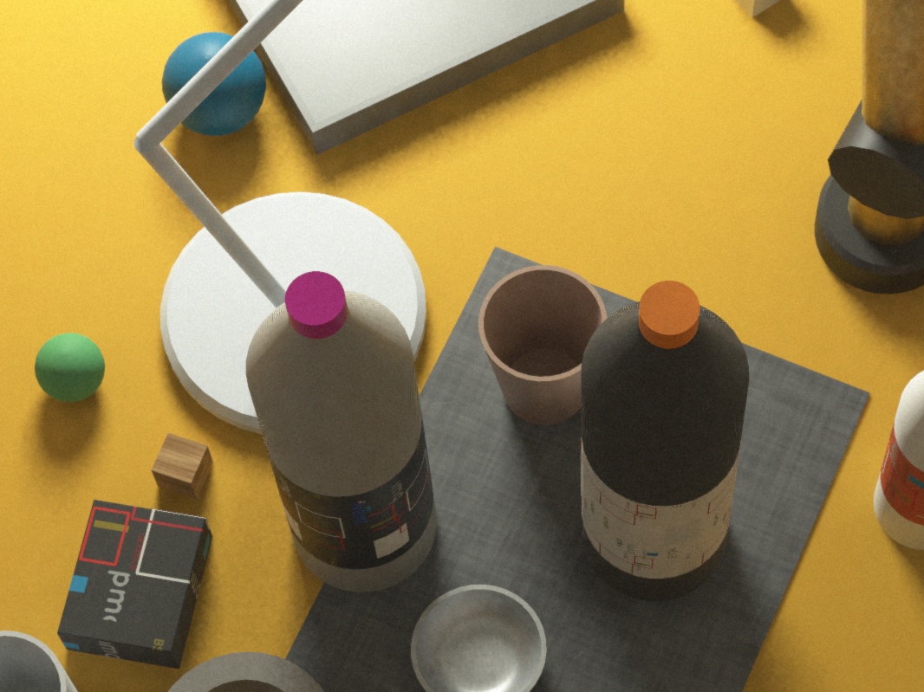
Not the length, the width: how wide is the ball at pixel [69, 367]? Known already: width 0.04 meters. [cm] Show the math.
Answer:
Physical span = 4.0 cm (your figure)
Answer: 4.0 cm
